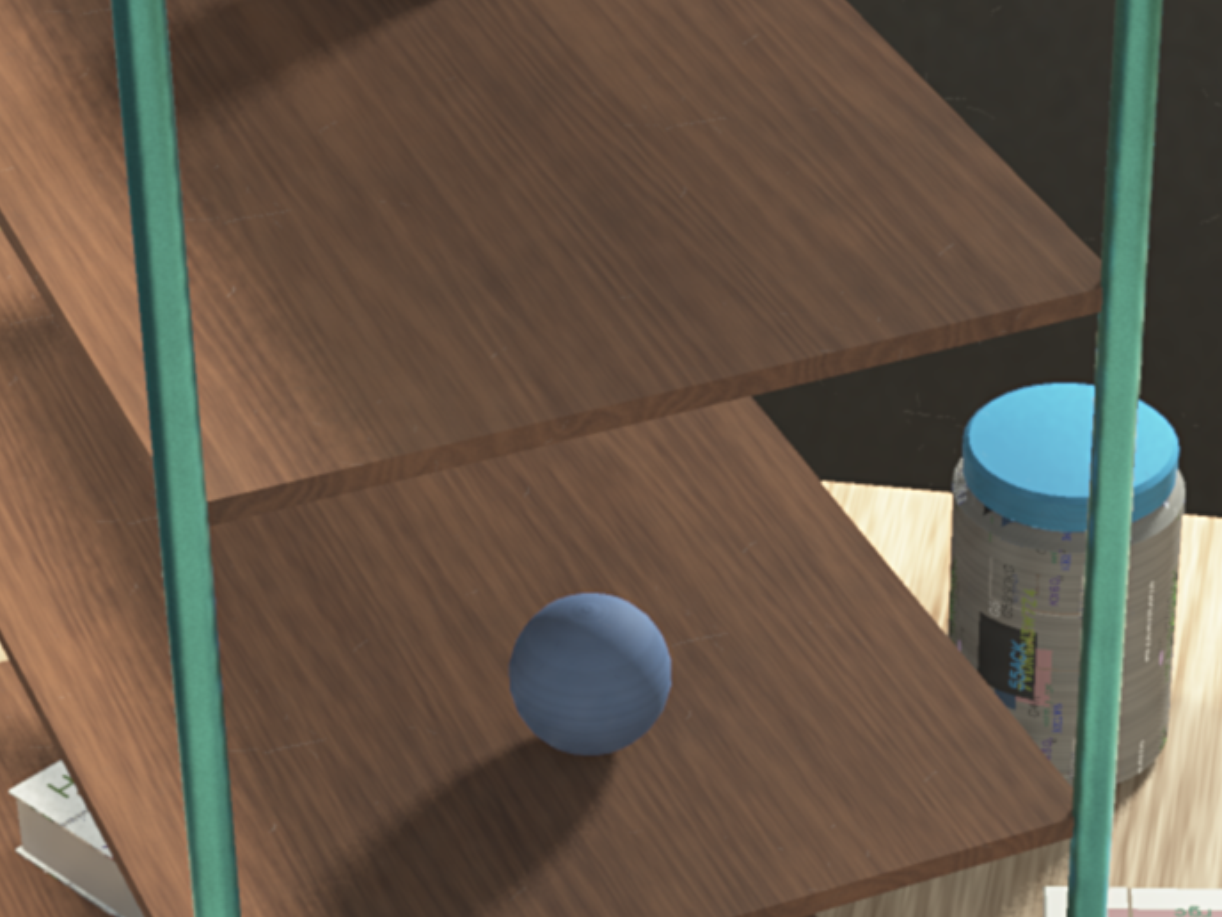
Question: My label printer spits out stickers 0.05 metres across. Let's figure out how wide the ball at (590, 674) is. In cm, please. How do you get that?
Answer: Depth ≈ 125.4 cm
Edges: (510, 674), (670, 674)
Size in the image = 670 − 510 = 160 px
Focal length ≈ 4380 px
True size = depth × size in the image / focal length = 125.4 × 160 / 4380 = 4.6 cm
